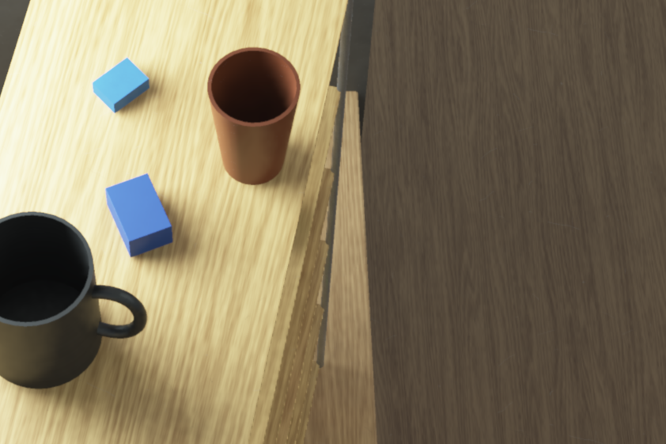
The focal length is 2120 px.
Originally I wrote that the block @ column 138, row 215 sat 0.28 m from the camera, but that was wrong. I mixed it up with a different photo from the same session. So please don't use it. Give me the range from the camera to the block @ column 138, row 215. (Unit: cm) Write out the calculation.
True size ≈ 3.7 cm
Opposite edges: (116, 225), (161, 205)
Size in the image = √((161 - 116)² + (225 - 205)²) = 49 px
Depth = focal length · true size / size in the image = 2120 · 3.7 / 49 = 160.1 cm
